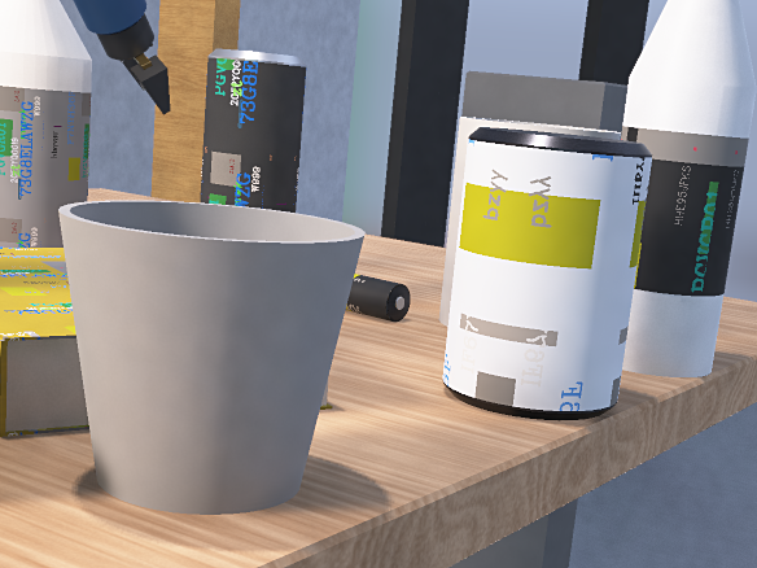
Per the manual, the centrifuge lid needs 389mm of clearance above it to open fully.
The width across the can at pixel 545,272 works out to 71mm.
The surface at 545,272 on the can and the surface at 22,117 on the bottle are 320mm apart.
